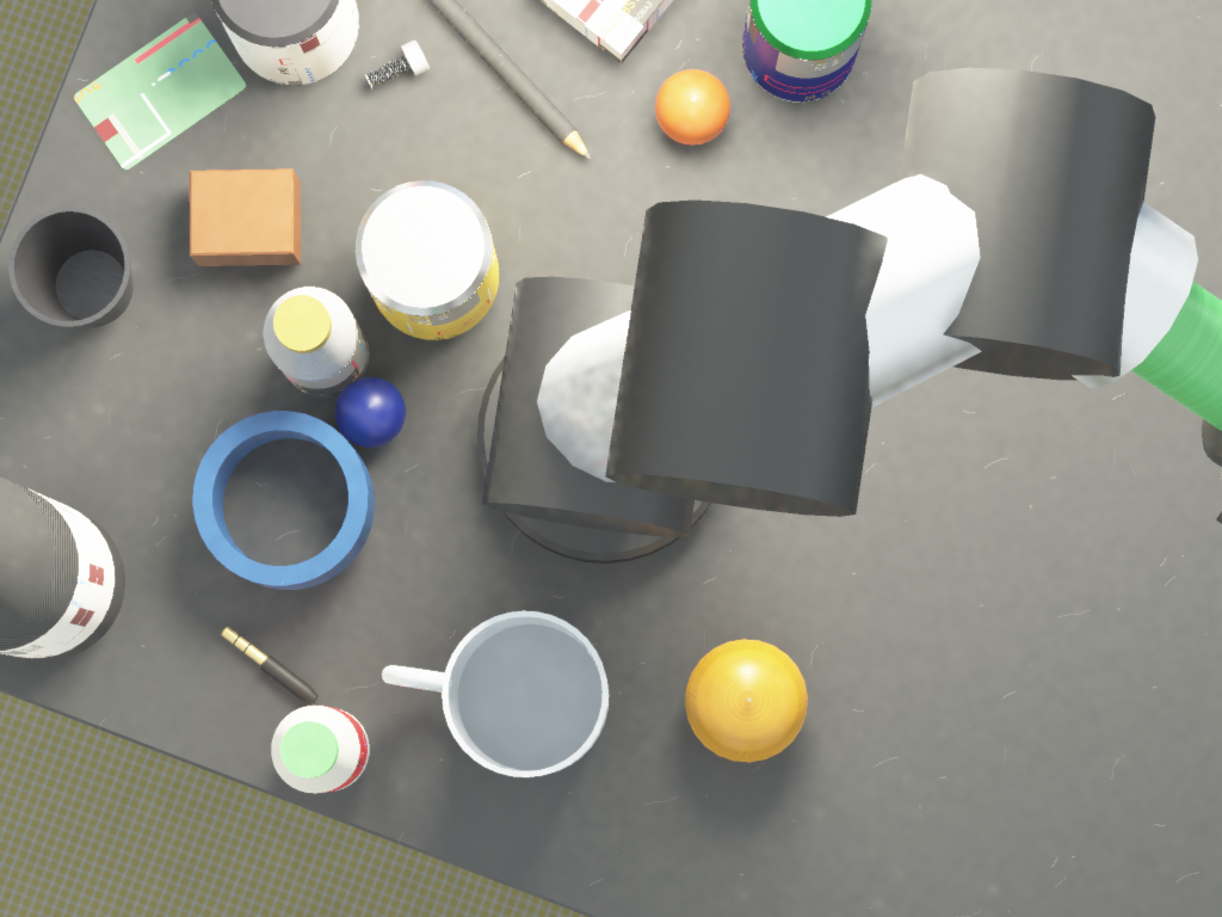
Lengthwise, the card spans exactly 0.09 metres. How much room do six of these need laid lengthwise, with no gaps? 0.54 metres
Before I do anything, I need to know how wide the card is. 0.06 metres
